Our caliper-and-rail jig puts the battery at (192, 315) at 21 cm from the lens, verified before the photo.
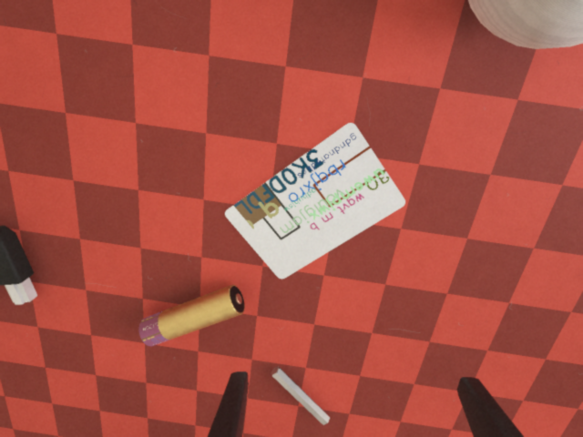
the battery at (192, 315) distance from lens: 21 cm
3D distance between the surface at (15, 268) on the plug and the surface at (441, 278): 25 cm
